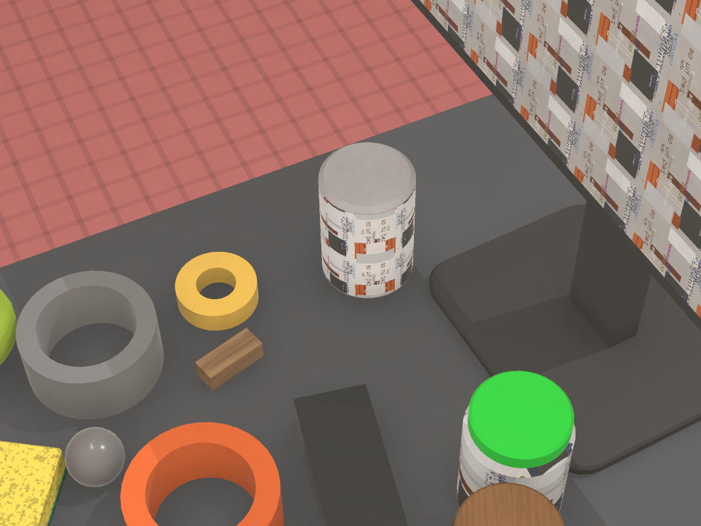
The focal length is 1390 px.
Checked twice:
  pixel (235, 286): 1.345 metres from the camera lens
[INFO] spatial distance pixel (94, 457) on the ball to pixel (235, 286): 0.234 metres
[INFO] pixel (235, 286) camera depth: 1.345 metres
